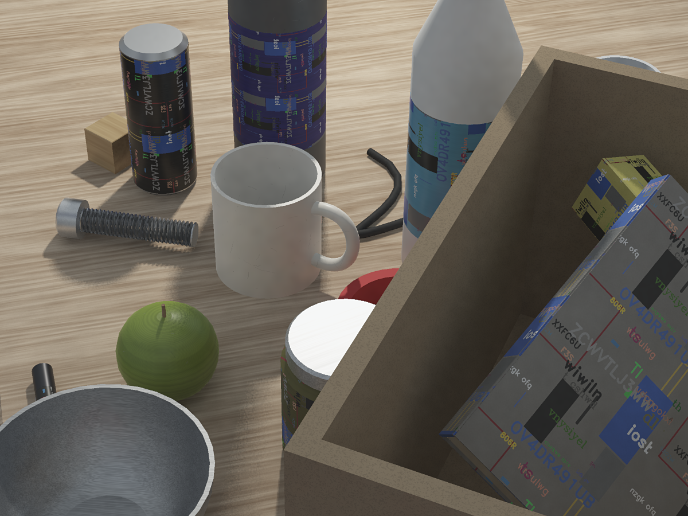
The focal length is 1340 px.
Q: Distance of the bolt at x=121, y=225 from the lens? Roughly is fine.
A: 103 centimetres
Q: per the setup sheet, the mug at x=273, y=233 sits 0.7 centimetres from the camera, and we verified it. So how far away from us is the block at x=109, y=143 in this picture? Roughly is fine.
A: 110 centimetres
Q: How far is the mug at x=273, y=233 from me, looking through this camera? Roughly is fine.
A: I think there's been a mix-up: it looks like 96 centimetres, not 0.7 centimetres.
